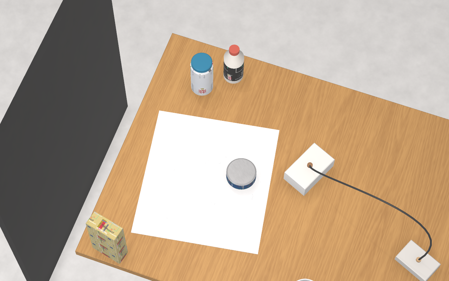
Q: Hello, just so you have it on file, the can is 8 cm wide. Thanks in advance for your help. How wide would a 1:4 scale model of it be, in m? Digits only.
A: 0.02
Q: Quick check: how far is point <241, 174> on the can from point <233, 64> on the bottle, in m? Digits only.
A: 0.31
